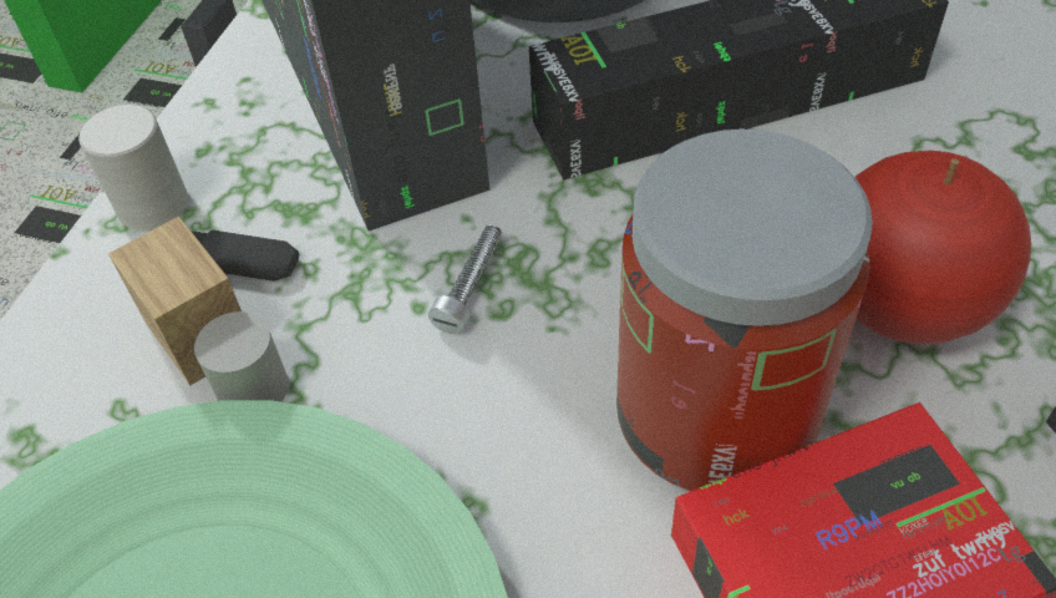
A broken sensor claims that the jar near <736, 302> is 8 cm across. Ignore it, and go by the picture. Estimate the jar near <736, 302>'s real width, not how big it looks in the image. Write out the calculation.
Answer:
Distance: about 30.5 cm
Edge pixels: (621, 306), (856, 315)
Size in pixels = sqrt((856 - 621)^2 + (315 - 306)^2) = 235 px
Focal length: about 1040 px
True size = distance * size in pixels / focal length = 30.5 * 235 / 1040 = 6.9 cm
